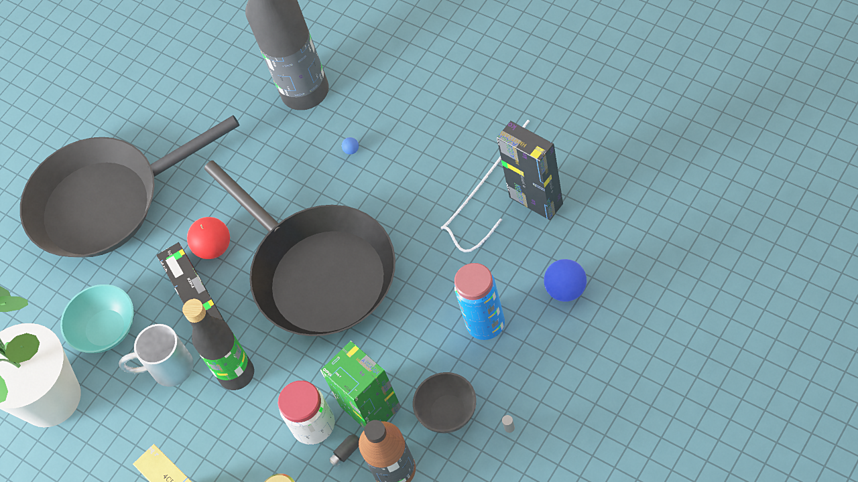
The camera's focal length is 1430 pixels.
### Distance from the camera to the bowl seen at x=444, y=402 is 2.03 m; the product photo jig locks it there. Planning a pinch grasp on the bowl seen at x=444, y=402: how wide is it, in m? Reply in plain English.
0.09 m

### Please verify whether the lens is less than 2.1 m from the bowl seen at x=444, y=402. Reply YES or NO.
YES.

